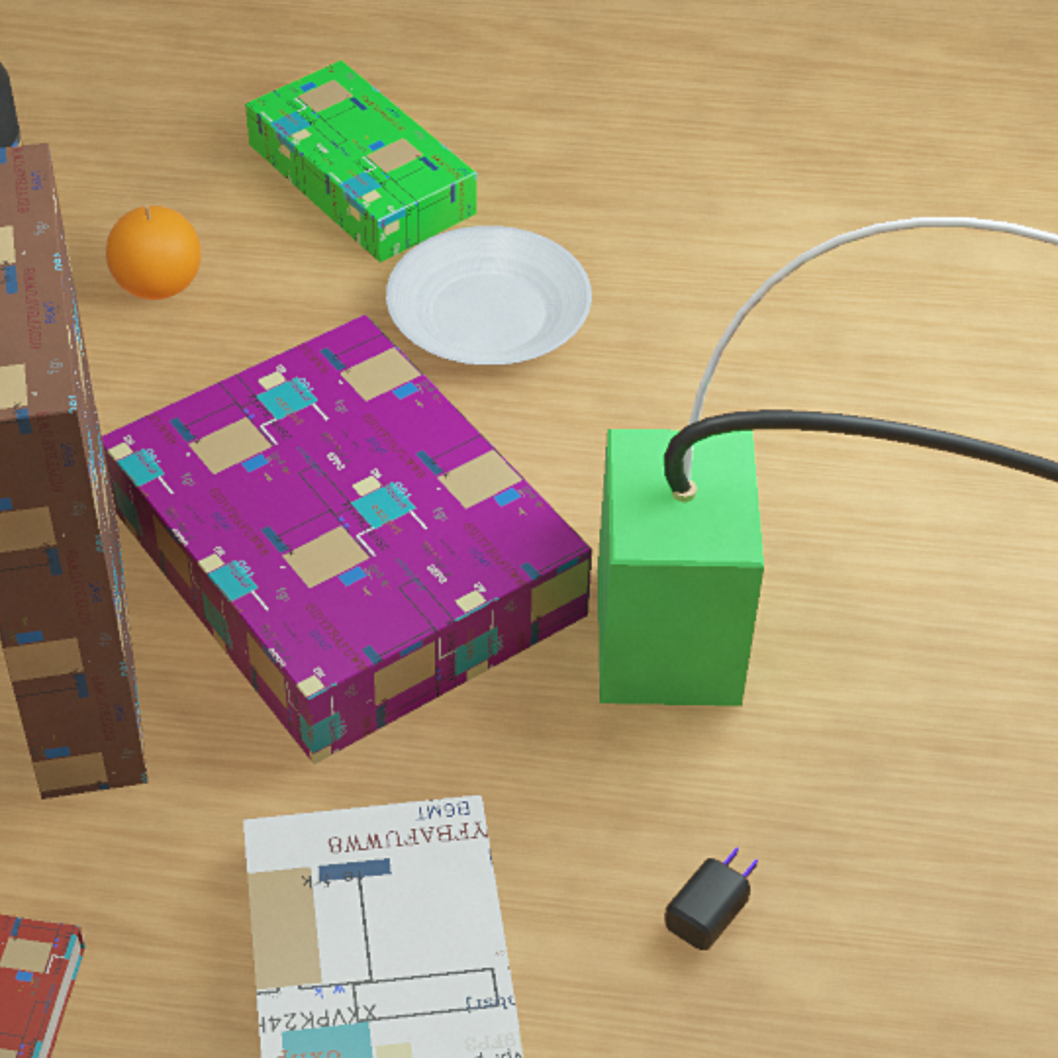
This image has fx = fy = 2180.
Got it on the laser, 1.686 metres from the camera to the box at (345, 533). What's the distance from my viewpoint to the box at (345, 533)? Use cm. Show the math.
Depth = 168.6 cm (given)
There's nothing to calculate: the depth is 168.6 cm.
